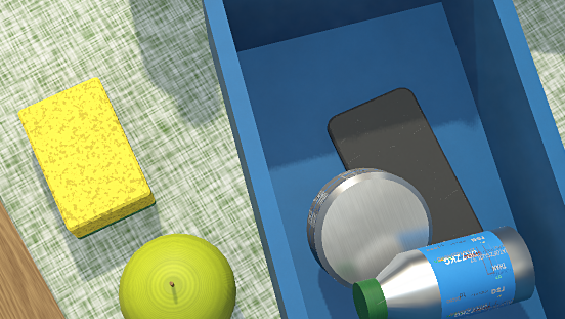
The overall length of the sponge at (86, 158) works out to 10.4 centimeters.
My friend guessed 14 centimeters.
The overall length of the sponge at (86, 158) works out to 10.4 centimeters.
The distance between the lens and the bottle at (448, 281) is 63.9 centimeters.
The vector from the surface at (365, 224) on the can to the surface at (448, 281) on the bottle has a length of 7.2 centimeters.
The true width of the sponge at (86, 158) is 6.4 centimeters.
